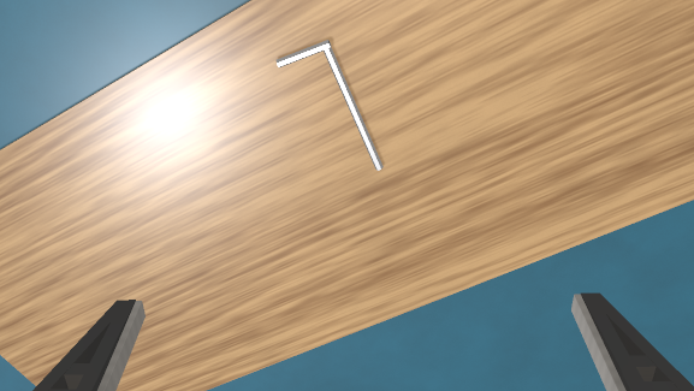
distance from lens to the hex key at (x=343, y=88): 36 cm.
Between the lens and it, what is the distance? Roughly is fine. 36 cm
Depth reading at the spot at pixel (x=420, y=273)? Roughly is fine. approx. 43 cm
